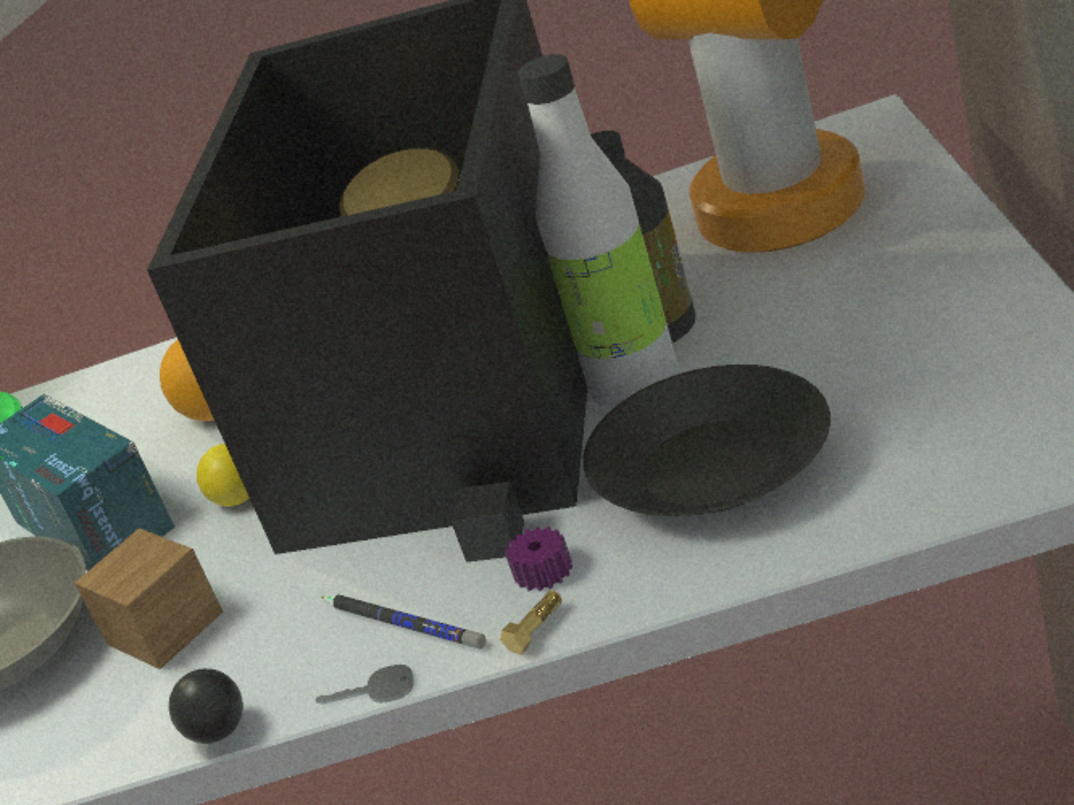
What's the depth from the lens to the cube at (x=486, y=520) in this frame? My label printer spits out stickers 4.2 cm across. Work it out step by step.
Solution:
Real size ≈ 4.1 cm
Opposite edges: (454, 526), (521, 517)
Size in pixels = √((521 − 454)² + (526 − 517)²) = 68 px
Focal length ≈ 1790 px
Depth = focal length × real size ÷ size in pixels = 1790 × 4.1 ÷ 68 = 107.9 cm
